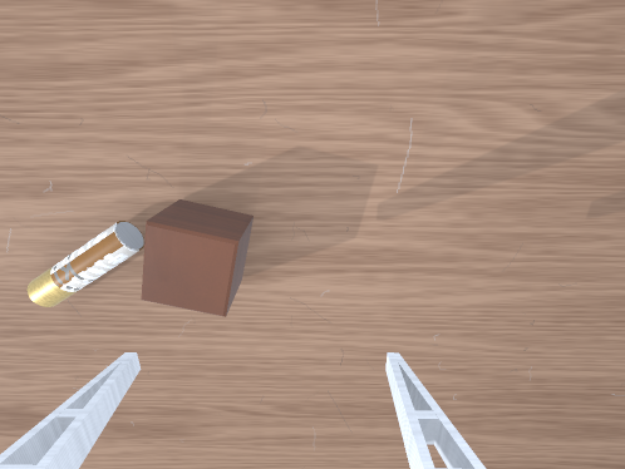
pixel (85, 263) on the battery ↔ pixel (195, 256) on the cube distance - 0.07 metres.
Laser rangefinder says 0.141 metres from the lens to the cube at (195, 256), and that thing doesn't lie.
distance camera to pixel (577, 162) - 0.165 metres.
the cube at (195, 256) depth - 0.141 metres.
